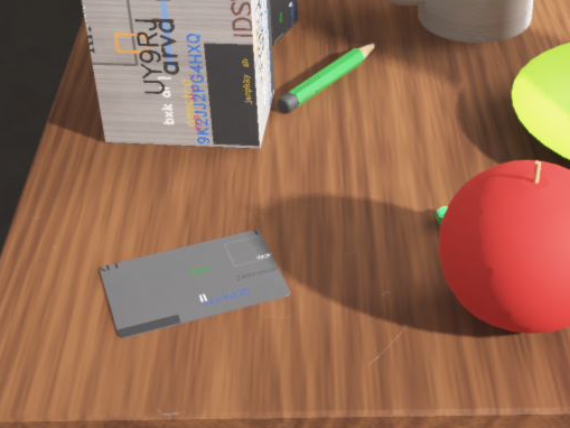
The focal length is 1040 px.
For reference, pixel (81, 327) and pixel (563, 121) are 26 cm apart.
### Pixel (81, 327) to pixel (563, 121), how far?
26 cm

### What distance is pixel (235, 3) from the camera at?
47.2 cm

